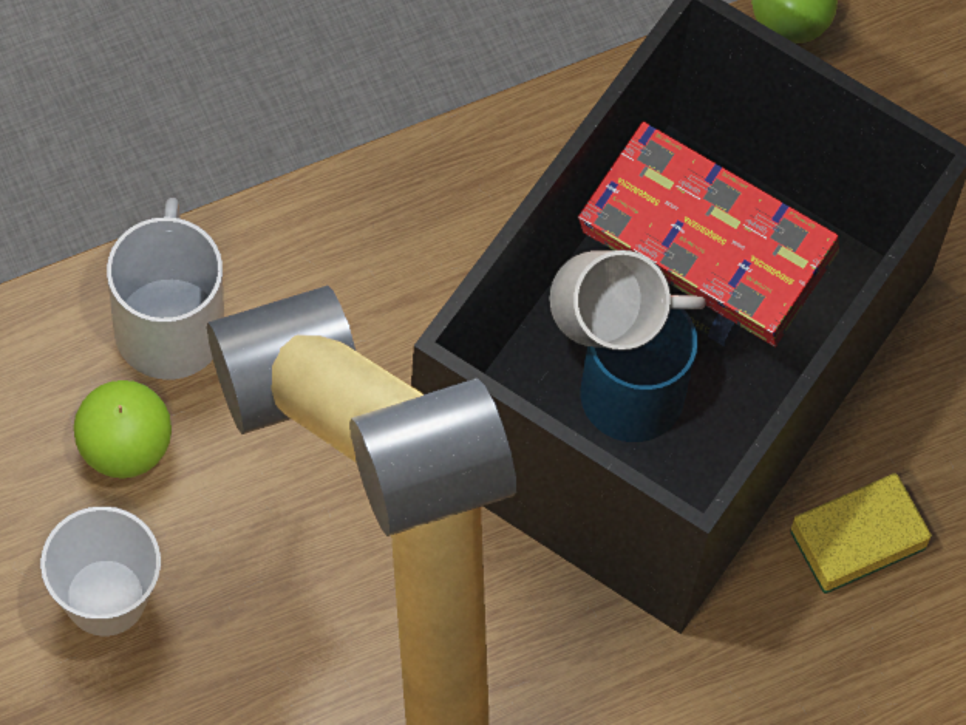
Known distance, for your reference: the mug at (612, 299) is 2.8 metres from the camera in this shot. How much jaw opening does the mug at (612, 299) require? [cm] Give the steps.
Depth ≈ 280.0 cm, as given
Opposite edges: (628, 252), (628, 348)
Apparent span = 348 - 252 = 96 px
Focal length ≈ 3760 px
True span = depth · apparent span / focal length = 280.0 · 96 / 3760 = 7.1 cm
